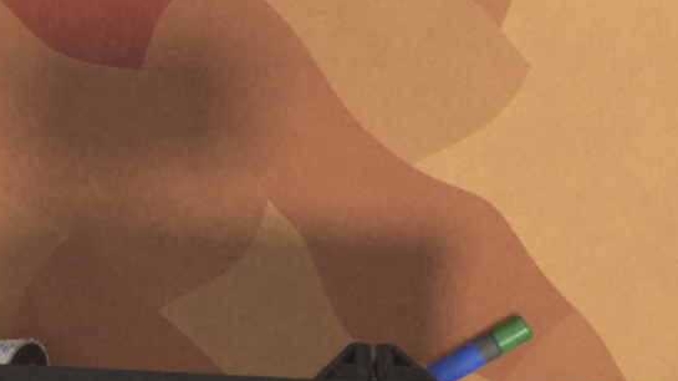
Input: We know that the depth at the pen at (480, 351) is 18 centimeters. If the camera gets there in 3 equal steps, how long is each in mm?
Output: 60 millimeters
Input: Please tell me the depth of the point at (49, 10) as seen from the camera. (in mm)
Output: 173 millimeters
